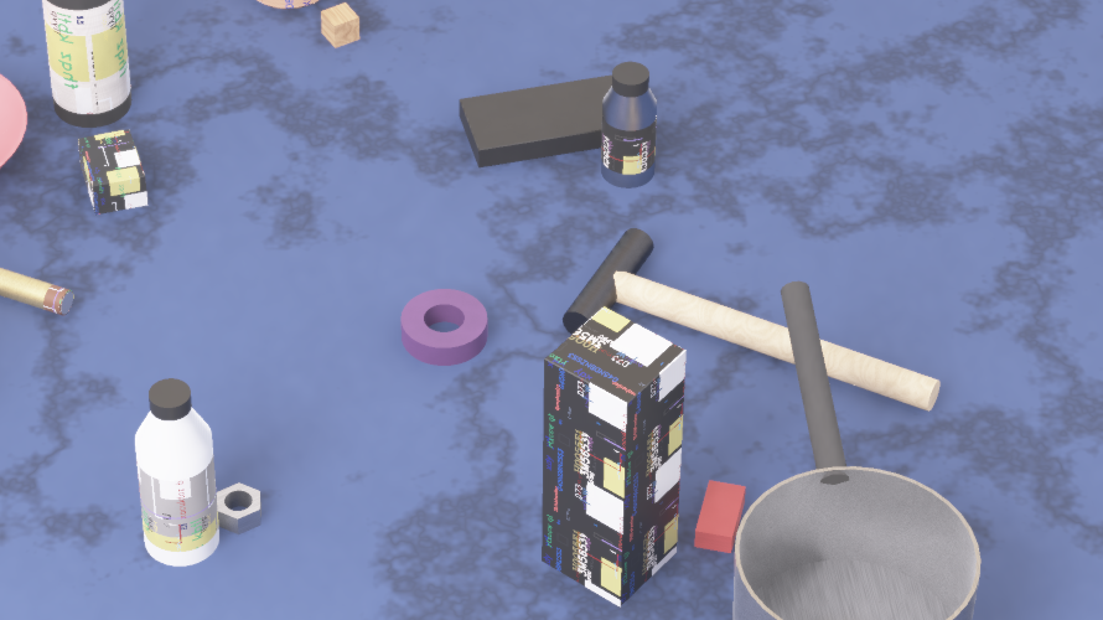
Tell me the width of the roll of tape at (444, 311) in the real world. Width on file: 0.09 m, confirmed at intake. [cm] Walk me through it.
Real size = 9.0 cm (given)
No estimate is needed, so the answer is 9.0 cm.
